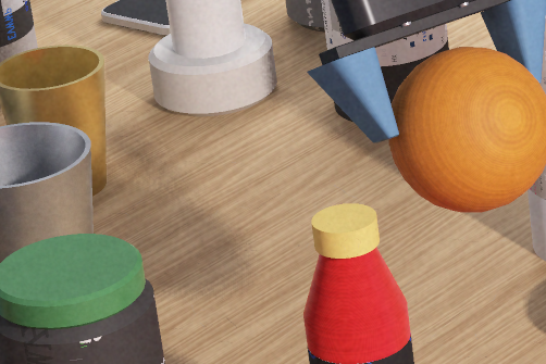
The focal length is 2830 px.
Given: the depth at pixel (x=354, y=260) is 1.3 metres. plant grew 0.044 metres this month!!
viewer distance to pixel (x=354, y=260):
1.3 metres.
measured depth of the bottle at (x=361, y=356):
1.3 metres.
